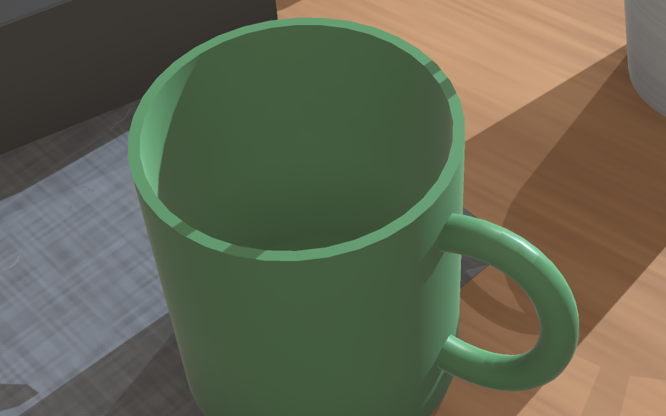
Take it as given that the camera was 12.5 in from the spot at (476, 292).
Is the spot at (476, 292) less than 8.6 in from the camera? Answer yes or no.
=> no
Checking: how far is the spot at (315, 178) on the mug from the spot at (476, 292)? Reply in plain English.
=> 2 in
